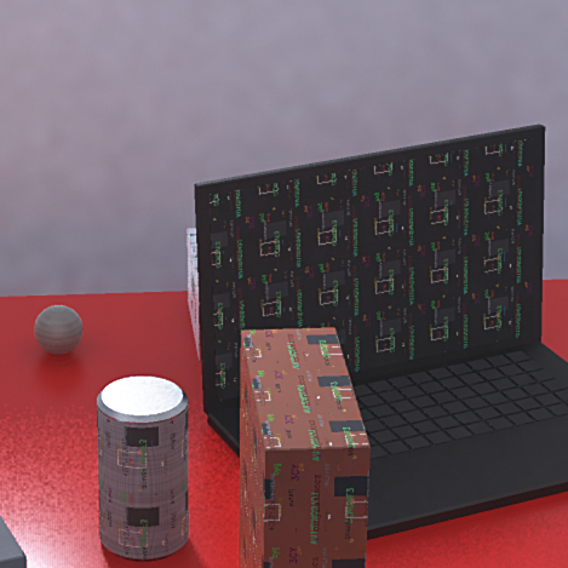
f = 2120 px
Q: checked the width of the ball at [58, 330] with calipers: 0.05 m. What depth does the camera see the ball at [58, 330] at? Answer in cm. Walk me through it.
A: Actual size ≈ 5.0 cm (from the question)
Edge pixels: (41, 346), (76, 312)
Size in the image = √((76 - 41)² + (346 - 312)²) = 49 px
Depth = focal length · actual size / size in the image = 2120 · 5.0 / 49 = 216.3 cm
